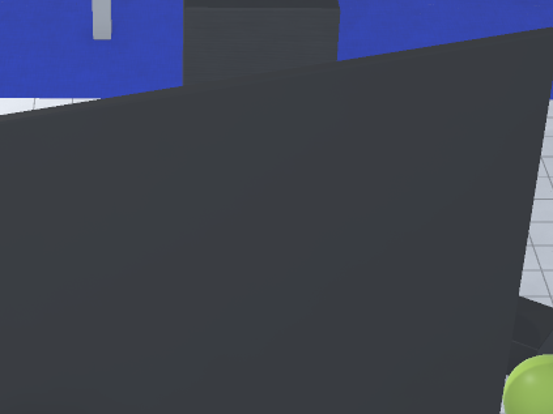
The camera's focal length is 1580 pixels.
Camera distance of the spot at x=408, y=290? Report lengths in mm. 909 mm, roughly.
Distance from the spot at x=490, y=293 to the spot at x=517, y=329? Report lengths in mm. Roughly 442 mm in a straight line.
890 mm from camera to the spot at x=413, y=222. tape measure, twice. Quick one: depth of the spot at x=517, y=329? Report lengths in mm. The camera is 1378 mm from the spot at x=517, y=329.
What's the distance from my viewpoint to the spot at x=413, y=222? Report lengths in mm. 890 mm.
